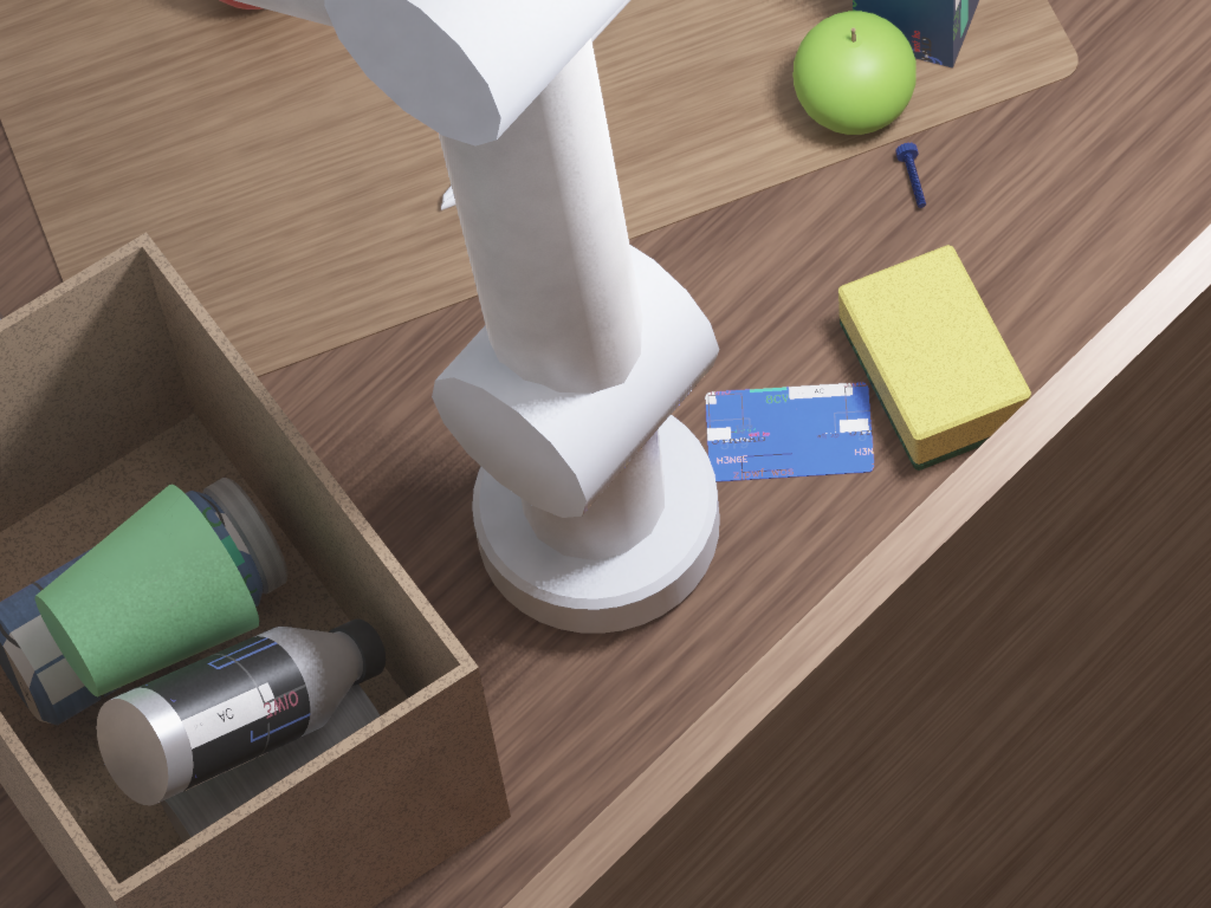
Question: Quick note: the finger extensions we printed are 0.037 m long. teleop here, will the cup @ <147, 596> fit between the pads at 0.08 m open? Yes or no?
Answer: No

